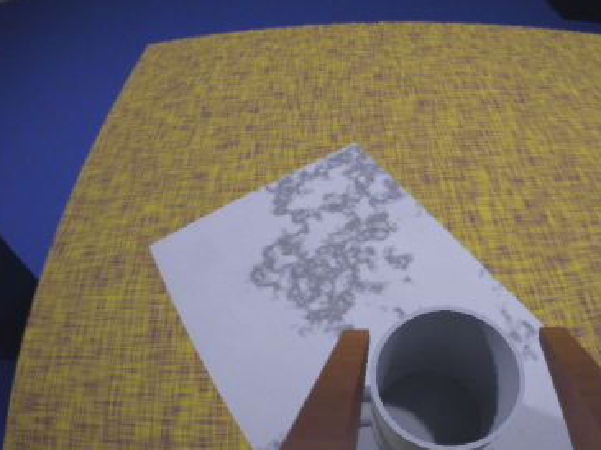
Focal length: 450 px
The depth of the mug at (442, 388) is 29.1cm.
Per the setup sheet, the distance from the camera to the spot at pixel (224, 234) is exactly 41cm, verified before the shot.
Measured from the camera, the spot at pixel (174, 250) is 40.5cm away.
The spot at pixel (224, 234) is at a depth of 41cm.
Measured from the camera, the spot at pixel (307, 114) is 50.9cm away.
